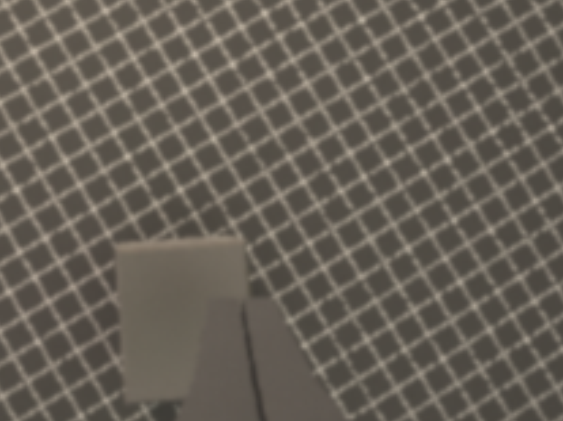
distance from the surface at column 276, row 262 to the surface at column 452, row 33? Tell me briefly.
I get 128 mm.
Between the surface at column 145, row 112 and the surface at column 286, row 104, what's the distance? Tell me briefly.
Around 61 mm, point to point.
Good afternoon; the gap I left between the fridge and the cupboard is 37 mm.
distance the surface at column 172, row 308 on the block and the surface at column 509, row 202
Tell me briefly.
Looks like 166 mm.
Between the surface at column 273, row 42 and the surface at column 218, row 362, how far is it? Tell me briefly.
Approximately 210 mm.
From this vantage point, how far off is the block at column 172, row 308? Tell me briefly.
Roughly 236 mm from the viewpoint.
